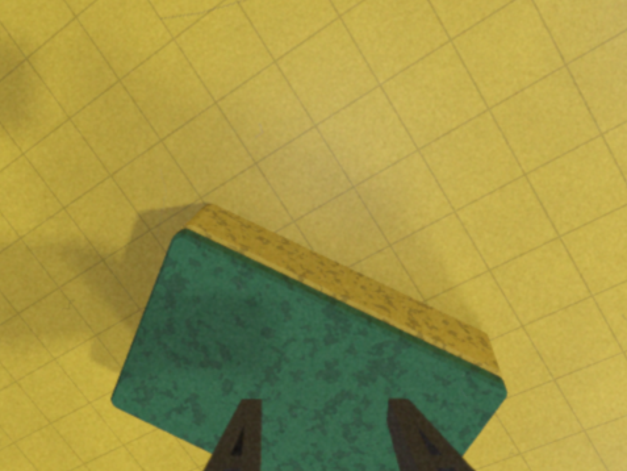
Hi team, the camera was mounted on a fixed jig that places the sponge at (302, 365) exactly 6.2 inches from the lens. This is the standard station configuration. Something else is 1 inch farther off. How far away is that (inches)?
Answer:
7.2 inches.
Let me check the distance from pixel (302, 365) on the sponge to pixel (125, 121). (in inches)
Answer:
Approx. 3.6 inches.
